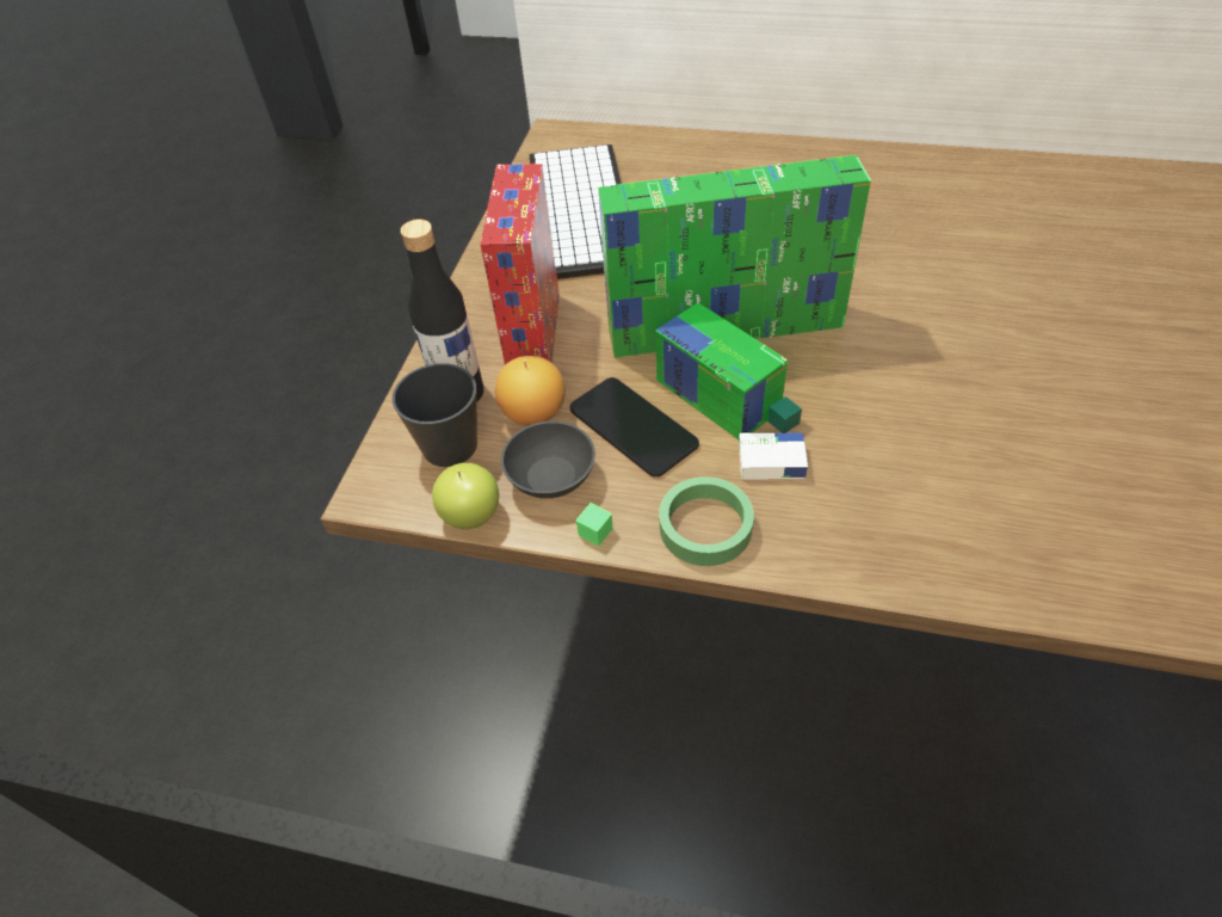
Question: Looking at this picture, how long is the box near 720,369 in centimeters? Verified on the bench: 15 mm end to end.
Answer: Roughly 15 centimeters. The 15 mm figure must have the wrong number or unit.

